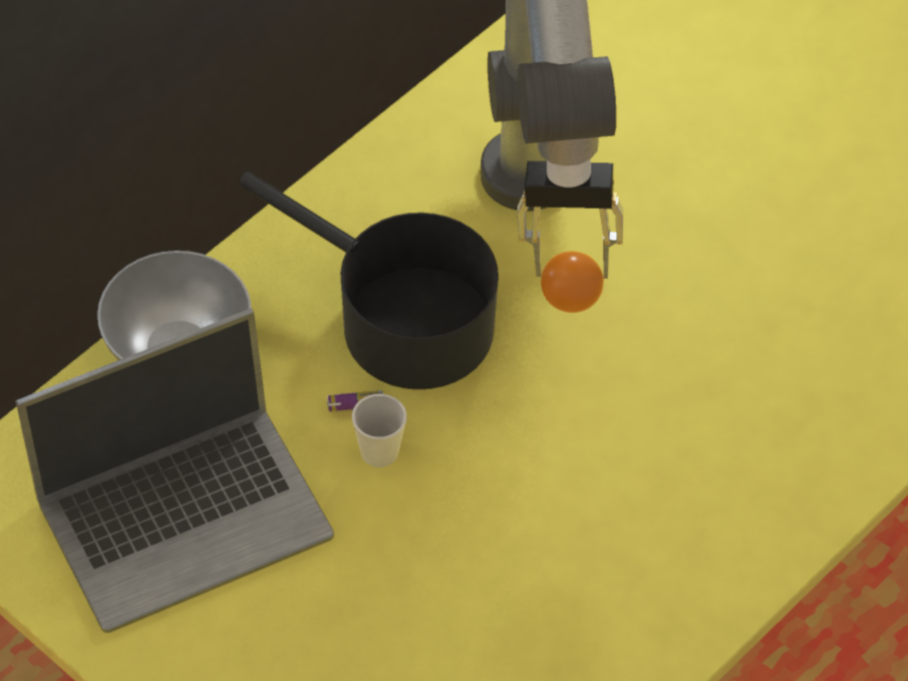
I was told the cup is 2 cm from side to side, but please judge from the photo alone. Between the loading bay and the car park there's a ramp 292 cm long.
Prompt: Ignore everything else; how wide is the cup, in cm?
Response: 6

